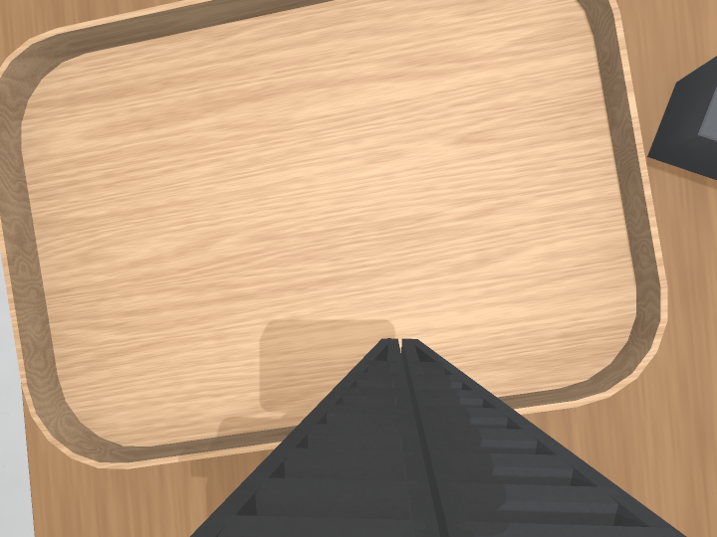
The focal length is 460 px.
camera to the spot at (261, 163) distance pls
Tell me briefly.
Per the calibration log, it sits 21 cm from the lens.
21 cm.
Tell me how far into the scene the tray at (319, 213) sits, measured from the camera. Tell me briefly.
20.8 cm.
